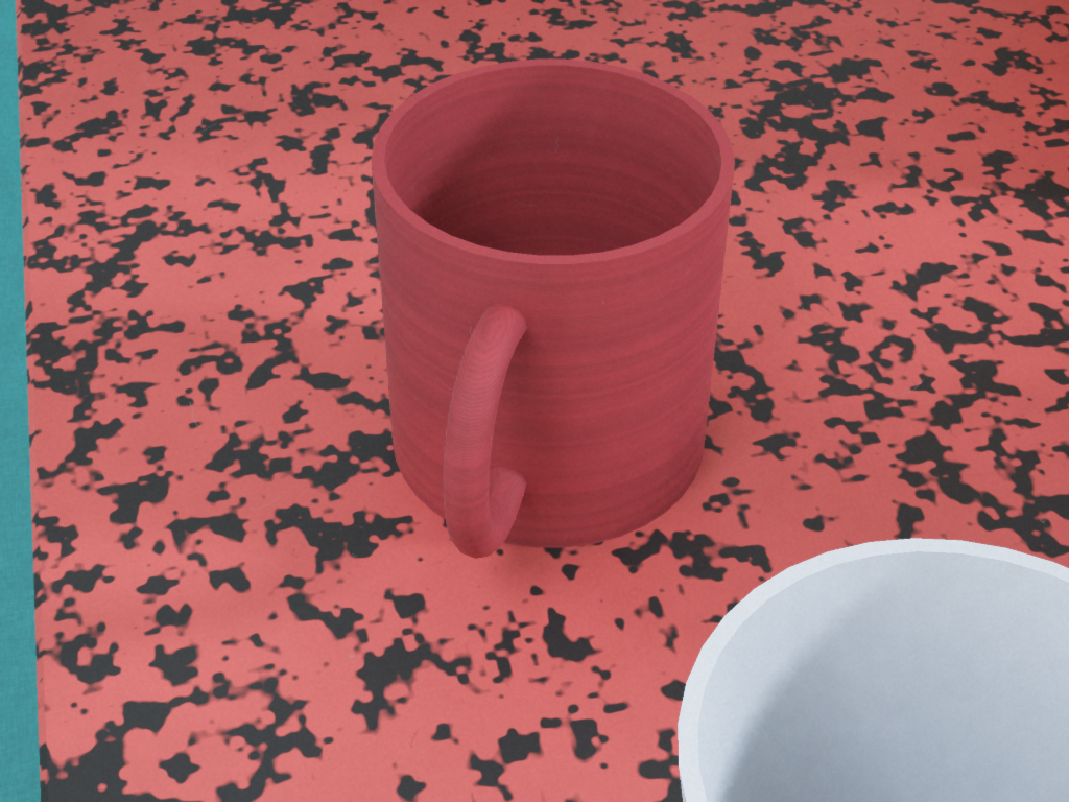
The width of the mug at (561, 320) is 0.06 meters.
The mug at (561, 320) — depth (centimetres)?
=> 26.1
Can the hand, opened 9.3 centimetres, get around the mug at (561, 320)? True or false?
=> True.
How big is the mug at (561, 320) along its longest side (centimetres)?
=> 9.1
